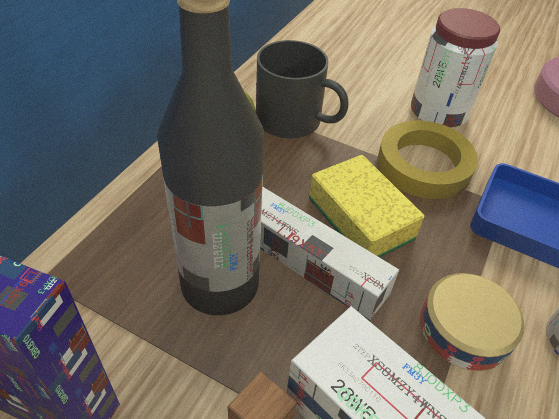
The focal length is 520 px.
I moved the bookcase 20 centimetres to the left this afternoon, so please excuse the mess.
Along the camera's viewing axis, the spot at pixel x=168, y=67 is 105.1 centimetres out.
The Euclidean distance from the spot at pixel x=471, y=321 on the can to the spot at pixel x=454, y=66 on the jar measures 32 centimetres.
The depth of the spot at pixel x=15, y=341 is 26.9 centimetres.
